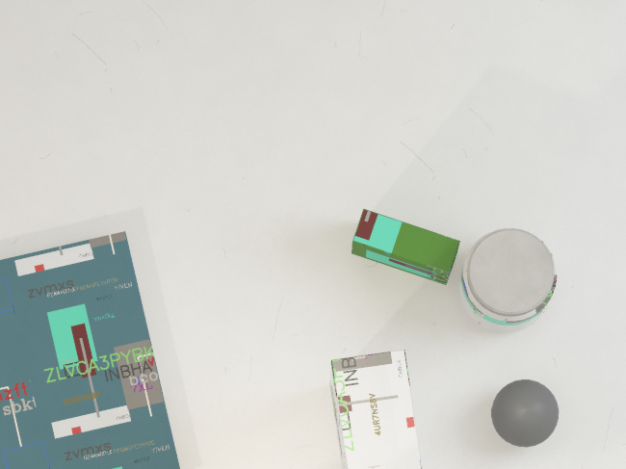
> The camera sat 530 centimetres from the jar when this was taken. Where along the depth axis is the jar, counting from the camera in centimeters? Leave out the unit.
530
